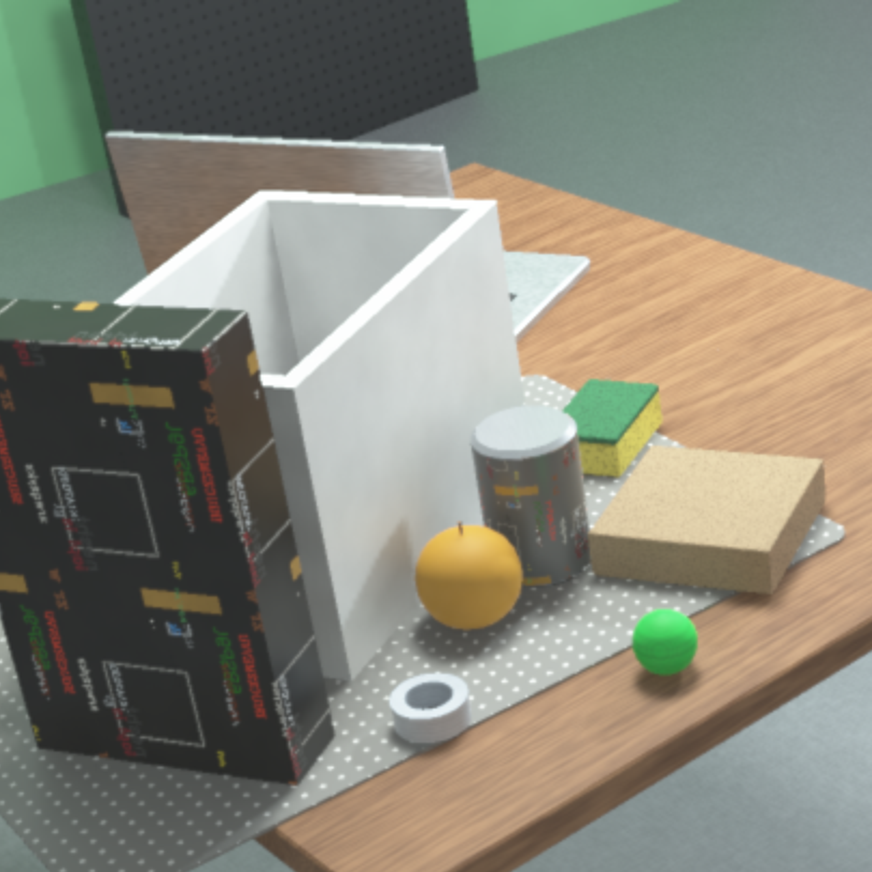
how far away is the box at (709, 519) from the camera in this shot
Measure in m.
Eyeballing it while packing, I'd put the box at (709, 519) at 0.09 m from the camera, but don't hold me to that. 1.52
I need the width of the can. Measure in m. 0.07
